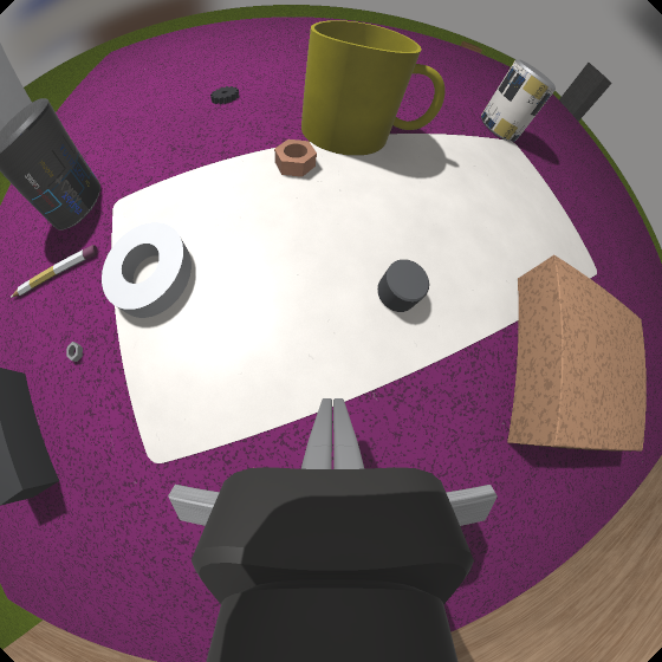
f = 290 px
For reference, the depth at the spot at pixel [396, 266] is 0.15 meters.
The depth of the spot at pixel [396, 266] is 0.15 meters.
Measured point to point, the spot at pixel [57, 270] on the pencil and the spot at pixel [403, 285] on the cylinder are 0.24 meters apart.
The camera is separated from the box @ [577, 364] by 0.13 meters.
